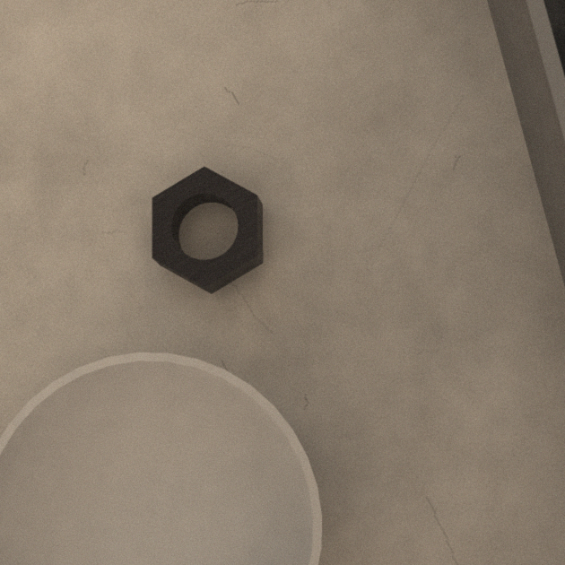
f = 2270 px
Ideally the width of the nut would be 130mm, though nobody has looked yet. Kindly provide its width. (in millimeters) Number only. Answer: 44
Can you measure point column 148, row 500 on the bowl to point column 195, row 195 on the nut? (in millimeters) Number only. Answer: 112
